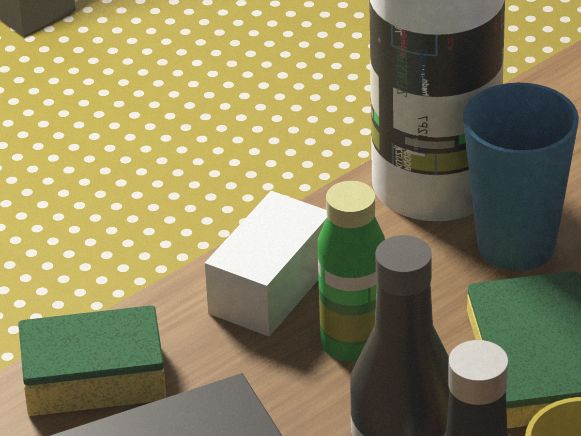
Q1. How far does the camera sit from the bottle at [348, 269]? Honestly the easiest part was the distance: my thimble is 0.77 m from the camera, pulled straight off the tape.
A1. 1.6 m.

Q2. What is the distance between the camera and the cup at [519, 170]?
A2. 1.7 m.

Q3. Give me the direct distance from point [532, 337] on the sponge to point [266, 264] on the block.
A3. I'd say 0.2 m.

